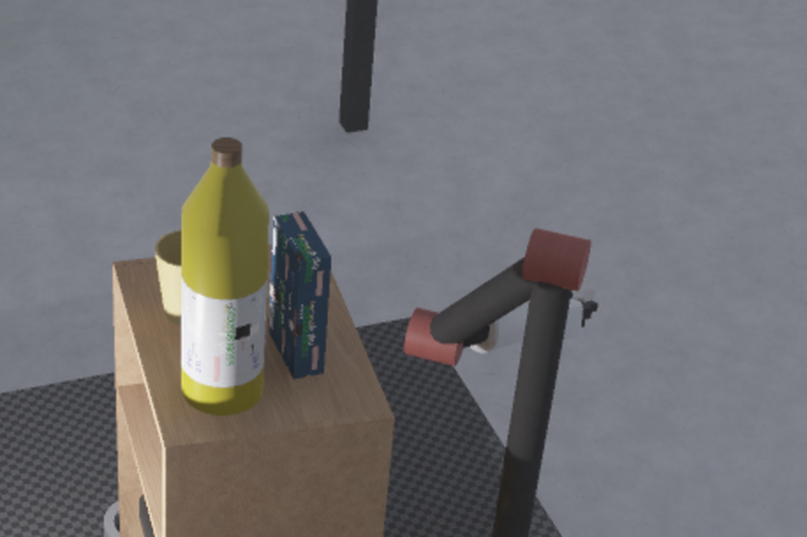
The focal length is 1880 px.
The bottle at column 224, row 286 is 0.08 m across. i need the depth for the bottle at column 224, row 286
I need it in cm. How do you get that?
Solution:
True size = 8.0 cm, as given
Opposite edges: (182, 276), (266, 276)
Size in pixels = 266 - 182 = 84 px
Distance from the camera = focal length * true size / size in pixels = 1880 * 8.0 / 84 = 179.0 cm
